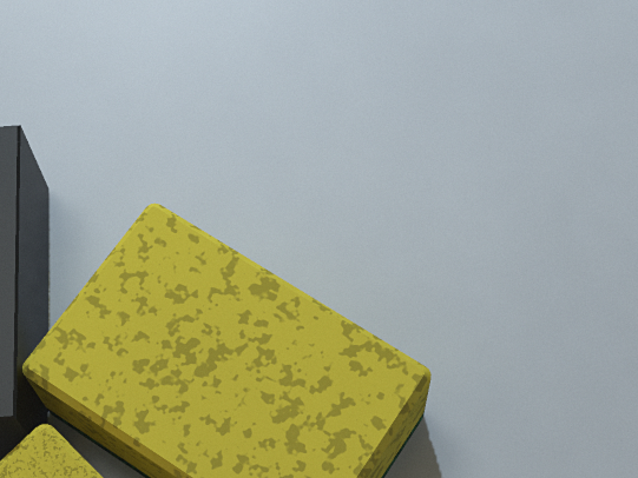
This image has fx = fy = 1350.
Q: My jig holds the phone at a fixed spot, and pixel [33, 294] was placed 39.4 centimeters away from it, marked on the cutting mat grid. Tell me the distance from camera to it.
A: I'll go with the given 39.4 centimeters.
